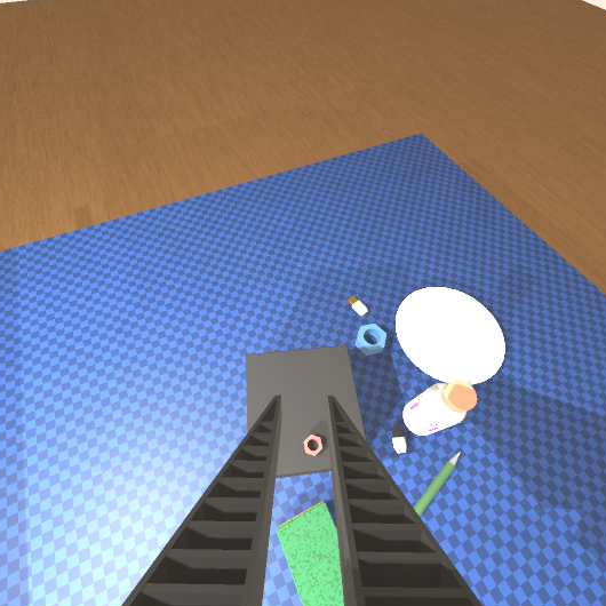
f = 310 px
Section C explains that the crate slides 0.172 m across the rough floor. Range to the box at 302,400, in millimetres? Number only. 324
